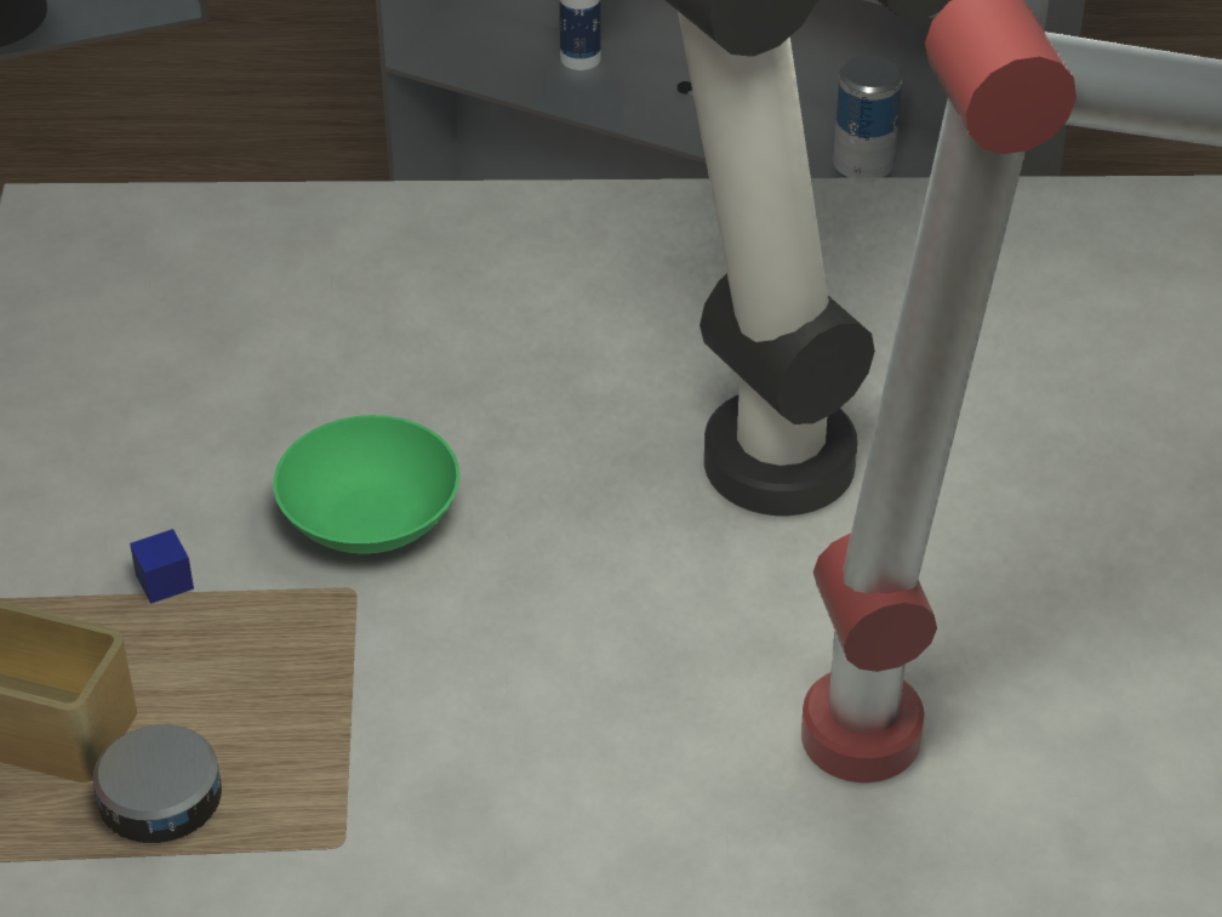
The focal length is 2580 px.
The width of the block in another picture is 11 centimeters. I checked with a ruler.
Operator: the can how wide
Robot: 8 centimeters
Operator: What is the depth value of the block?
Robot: 193 centimeters
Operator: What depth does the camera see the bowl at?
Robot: 205 centimeters
